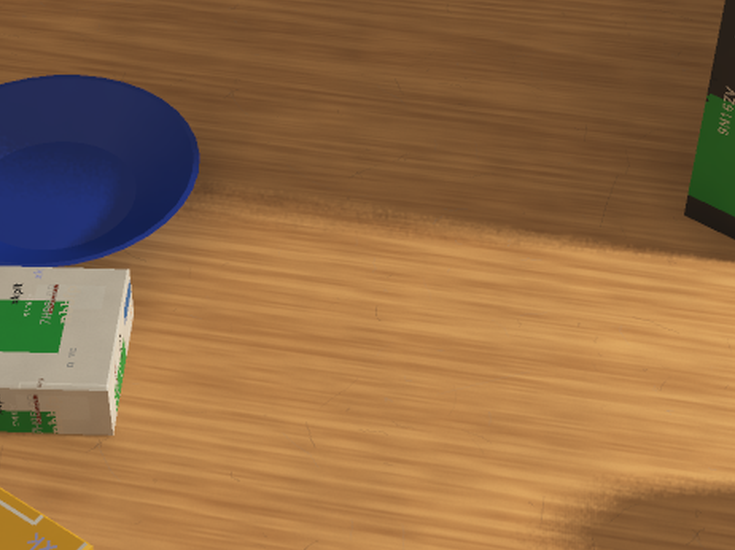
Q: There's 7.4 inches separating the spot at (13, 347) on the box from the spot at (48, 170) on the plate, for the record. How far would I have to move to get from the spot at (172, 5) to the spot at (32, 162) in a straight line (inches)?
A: 7.8
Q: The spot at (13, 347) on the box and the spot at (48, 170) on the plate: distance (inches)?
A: 7.4
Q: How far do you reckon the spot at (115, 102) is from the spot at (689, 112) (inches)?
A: 14.9
